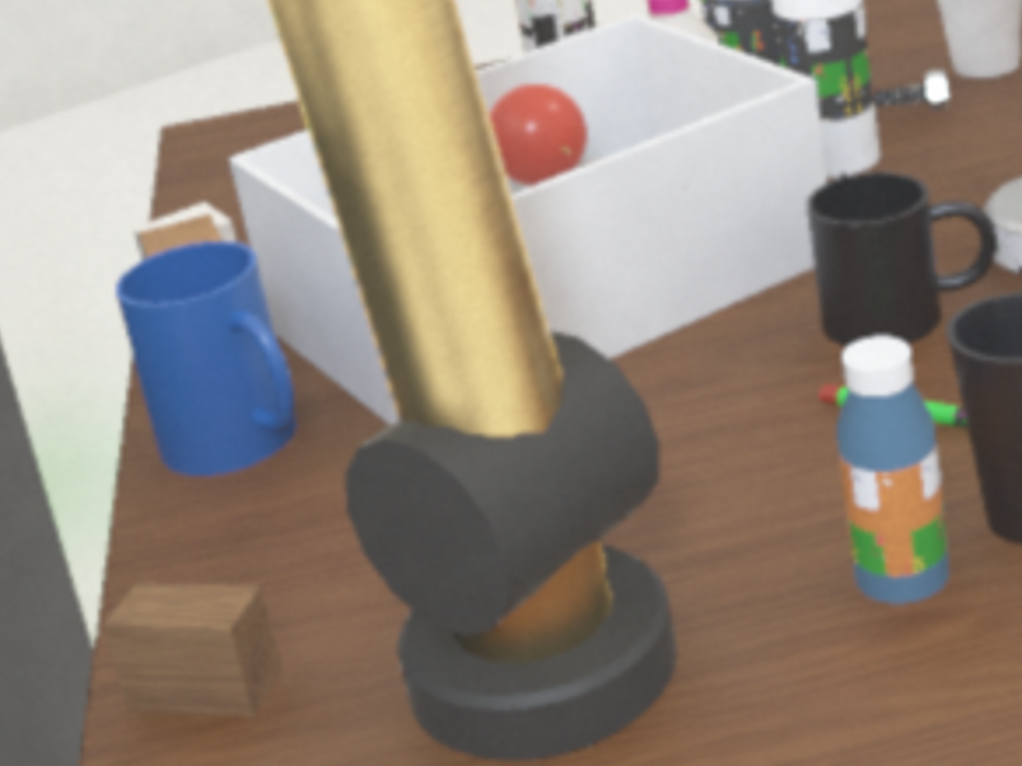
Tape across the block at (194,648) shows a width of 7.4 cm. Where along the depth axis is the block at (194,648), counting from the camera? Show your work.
Real size ≈ 7.4 cm (your figure)
Edge pixels: (110, 650), (274, 650)
Size in the image = 274 − 110 = 164 px
Focal length ≈ 2090 px
Distance = focal length × real size / size in the image = 2090 × 7.4 / 164 = 94.3 cm
